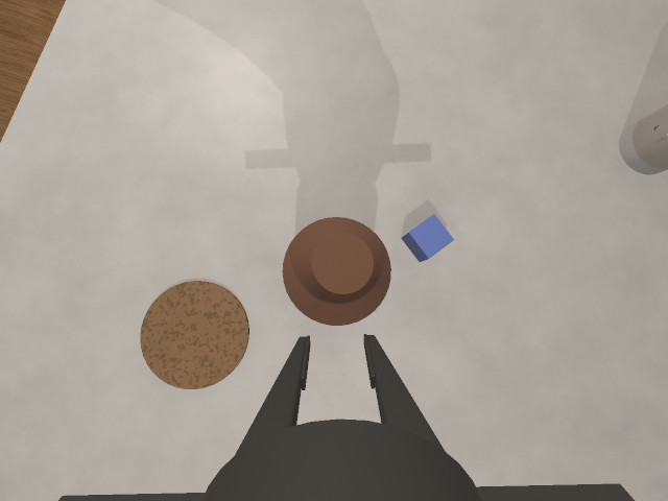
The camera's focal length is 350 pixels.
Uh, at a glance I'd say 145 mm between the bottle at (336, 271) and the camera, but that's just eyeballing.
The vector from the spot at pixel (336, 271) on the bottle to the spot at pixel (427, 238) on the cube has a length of 148 mm.
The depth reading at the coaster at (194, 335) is 296 mm.
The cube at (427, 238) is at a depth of 293 mm.
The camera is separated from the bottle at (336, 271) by 168 mm.
